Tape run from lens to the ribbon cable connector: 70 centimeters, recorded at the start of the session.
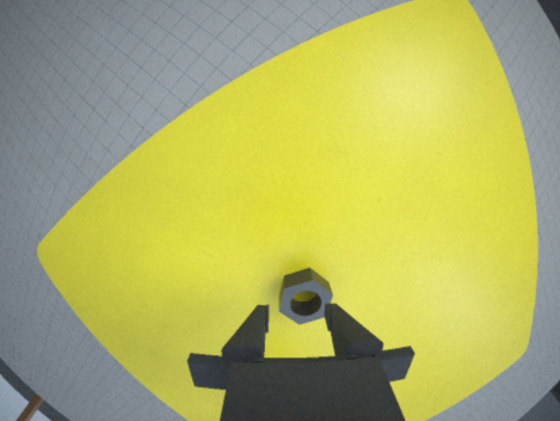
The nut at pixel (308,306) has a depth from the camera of 17.4 centimeters.
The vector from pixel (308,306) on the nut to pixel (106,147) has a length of 17.9 centimeters.
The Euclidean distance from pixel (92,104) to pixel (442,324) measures 33.7 centimeters.
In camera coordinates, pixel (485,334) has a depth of 20.2 centimeters.
